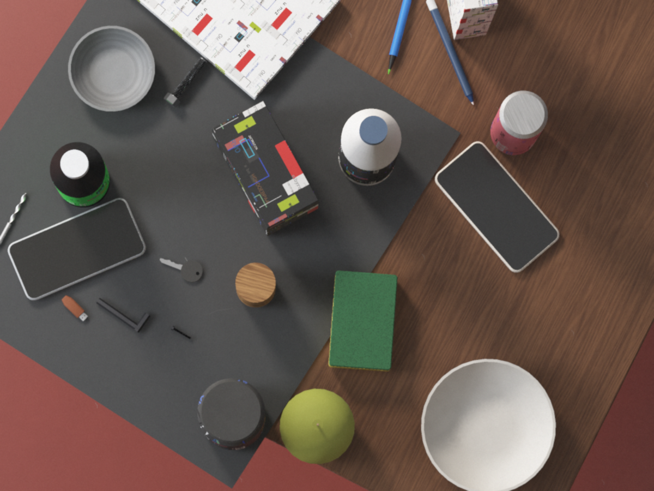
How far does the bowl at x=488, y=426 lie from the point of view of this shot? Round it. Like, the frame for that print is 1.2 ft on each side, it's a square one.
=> 10 ft
